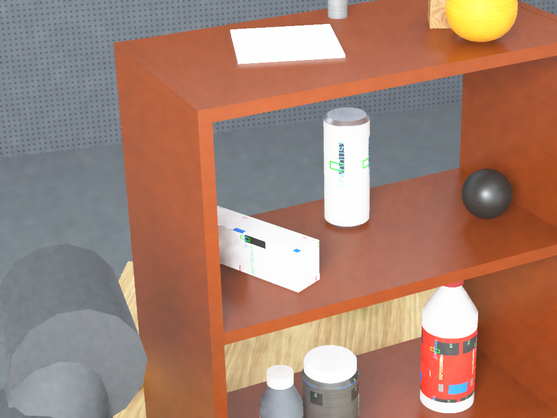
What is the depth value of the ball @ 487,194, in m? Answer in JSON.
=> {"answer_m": 1.41}
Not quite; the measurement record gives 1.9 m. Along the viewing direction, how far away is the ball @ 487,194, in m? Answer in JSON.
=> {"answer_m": 1.9}
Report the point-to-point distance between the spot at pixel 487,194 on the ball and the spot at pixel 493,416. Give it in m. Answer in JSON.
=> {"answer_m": 0.38}
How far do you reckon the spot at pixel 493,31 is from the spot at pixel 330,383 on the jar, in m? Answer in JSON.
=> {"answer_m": 0.57}
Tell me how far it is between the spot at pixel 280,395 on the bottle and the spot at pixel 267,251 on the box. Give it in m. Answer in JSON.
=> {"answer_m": 0.22}
